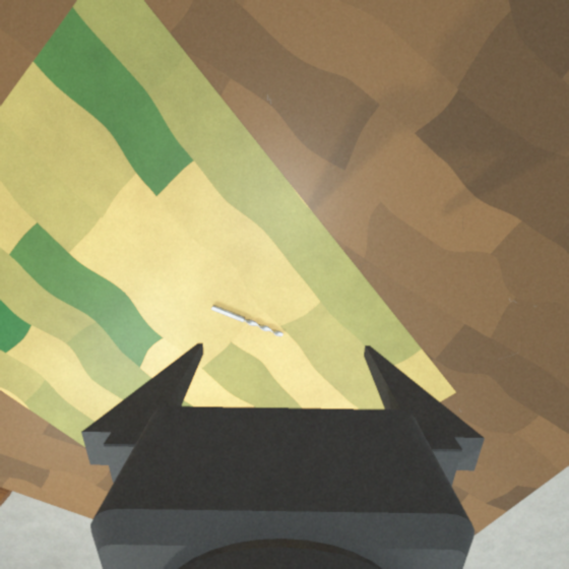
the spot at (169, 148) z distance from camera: 8.1 inches
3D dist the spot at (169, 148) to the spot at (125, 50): 2.4 inches
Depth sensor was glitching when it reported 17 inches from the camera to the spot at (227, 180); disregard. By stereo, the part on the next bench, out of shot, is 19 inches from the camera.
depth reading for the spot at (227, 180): 8.4 inches
